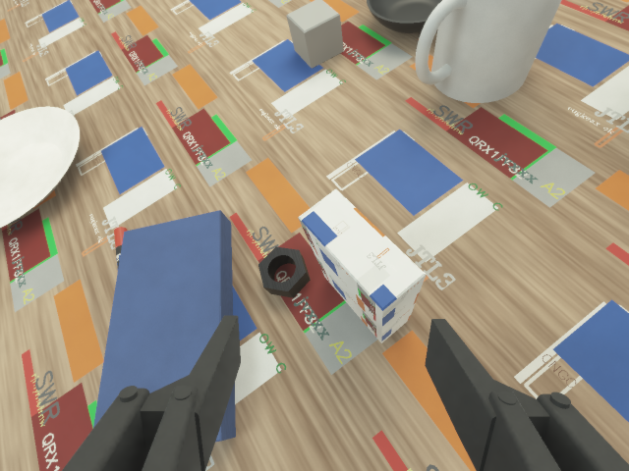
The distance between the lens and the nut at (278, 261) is 0.246 m.
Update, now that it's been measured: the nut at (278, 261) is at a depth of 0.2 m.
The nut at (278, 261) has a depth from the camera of 0.2 m.
